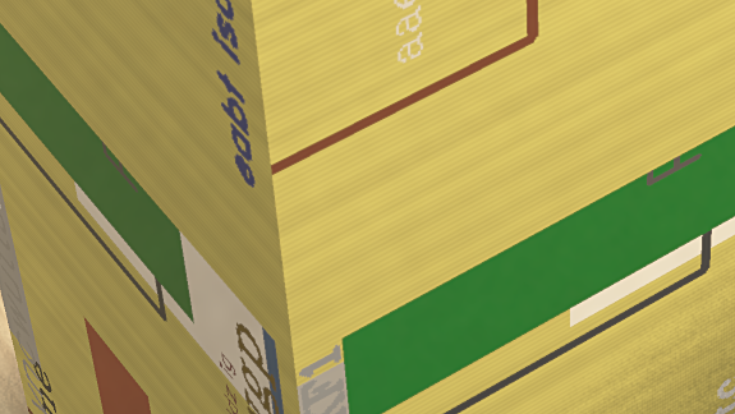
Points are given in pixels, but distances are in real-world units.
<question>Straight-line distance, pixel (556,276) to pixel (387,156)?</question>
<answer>2.9 cm</answer>
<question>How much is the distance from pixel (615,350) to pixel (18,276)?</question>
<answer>7.2 cm</answer>
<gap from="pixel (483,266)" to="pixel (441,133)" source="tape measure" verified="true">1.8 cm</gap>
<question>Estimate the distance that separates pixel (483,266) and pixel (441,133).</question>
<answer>1.8 cm</answer>
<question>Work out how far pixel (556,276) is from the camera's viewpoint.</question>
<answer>22.9 cm</answer>
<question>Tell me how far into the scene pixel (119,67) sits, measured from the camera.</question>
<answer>22 cm</answer>
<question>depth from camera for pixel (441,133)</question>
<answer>20.8 cm</answer>
